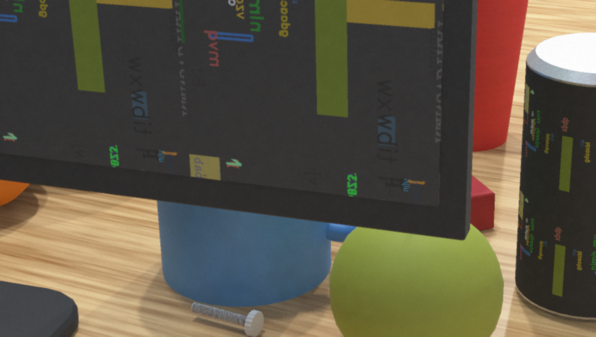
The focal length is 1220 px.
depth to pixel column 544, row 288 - 22 inches
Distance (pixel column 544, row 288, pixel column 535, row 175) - 2 inches
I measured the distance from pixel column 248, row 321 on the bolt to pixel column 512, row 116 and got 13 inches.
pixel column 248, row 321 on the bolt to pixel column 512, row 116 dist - 13 inches
